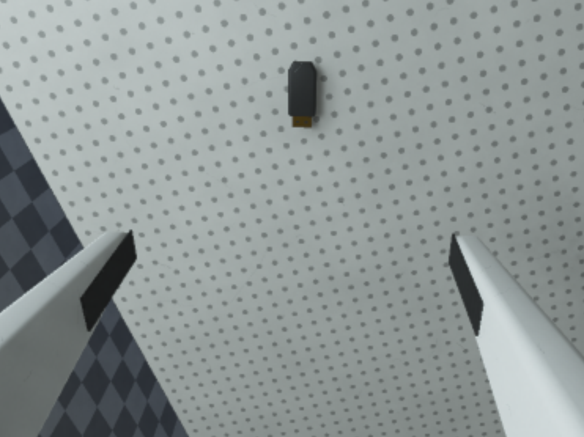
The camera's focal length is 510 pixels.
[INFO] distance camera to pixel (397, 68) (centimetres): 34.1
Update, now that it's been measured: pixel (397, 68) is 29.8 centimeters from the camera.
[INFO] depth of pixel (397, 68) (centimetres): 29.8
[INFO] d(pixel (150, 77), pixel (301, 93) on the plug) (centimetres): 9.3
